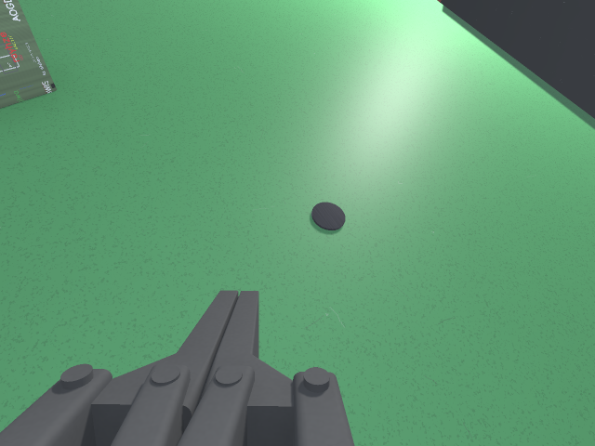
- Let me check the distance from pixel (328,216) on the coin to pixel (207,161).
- 102 mm
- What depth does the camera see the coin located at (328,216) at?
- 228 mm
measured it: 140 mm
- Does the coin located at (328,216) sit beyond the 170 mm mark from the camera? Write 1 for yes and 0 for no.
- 0
